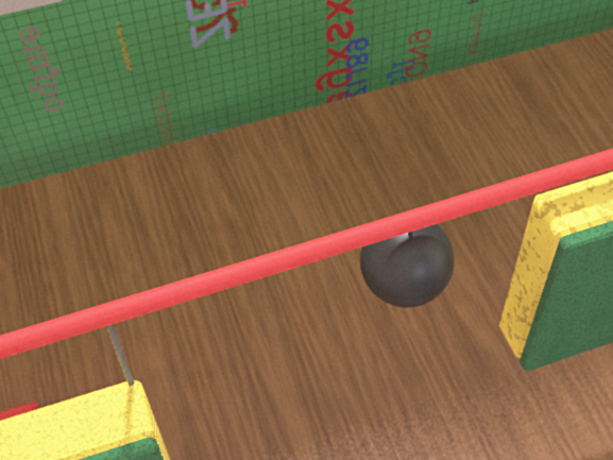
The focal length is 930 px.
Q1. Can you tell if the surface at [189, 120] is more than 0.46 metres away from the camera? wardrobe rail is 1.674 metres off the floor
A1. yep

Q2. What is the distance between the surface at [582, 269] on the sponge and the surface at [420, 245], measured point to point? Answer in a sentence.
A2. I get 0.066 metres.

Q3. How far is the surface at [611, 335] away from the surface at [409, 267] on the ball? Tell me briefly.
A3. About 0.129 metres, straight-line.

